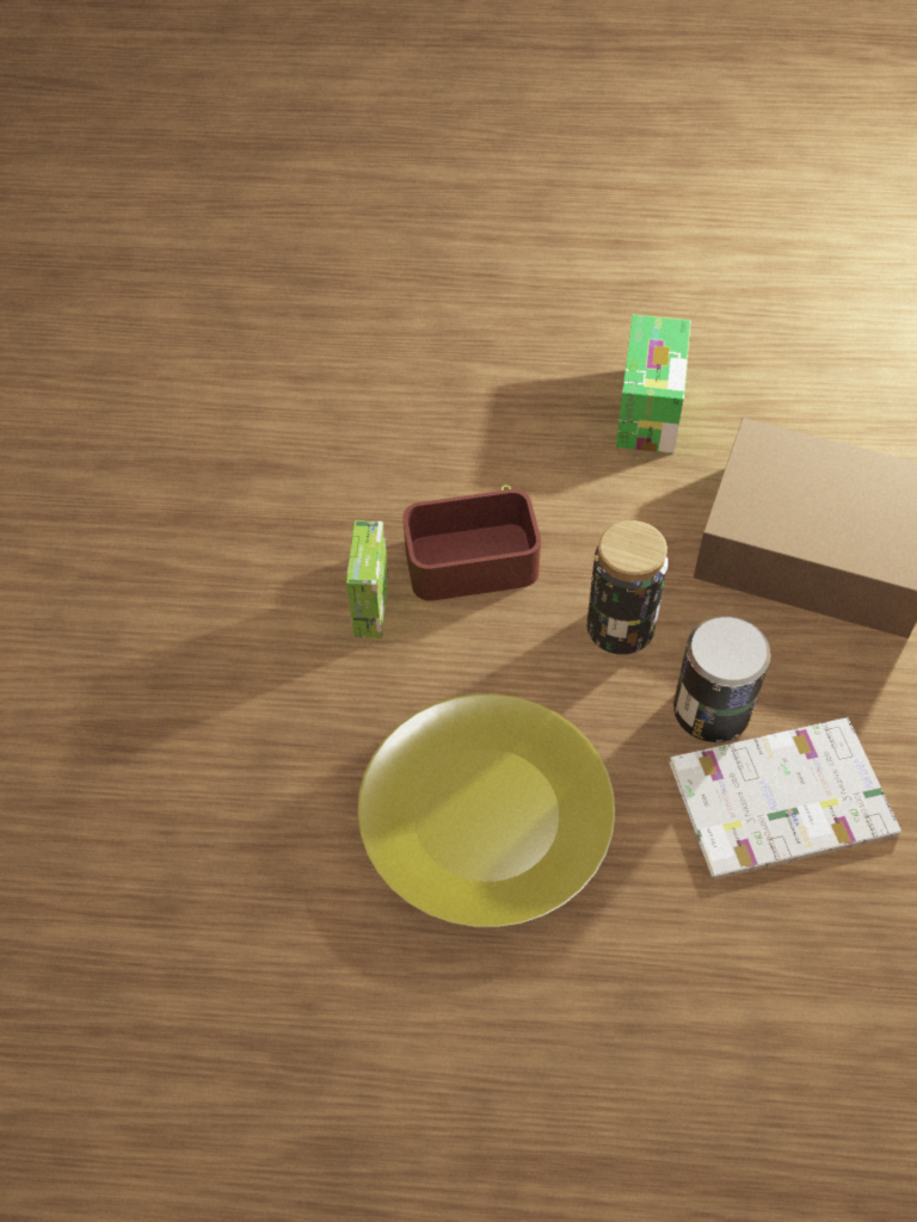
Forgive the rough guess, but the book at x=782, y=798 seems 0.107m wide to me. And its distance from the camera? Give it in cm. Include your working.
True size ≈ 12.2 cm
Endpoints: (771, 736), (800, 859)
Apparent size = √((800 − 771)² + (859 − 736)²) = 126 px
Focal length ≈ 1320 px
Distance = focal length × true size ÷ apparent size = 1320 × 12.2 ÷ 126 = 127.8 cm
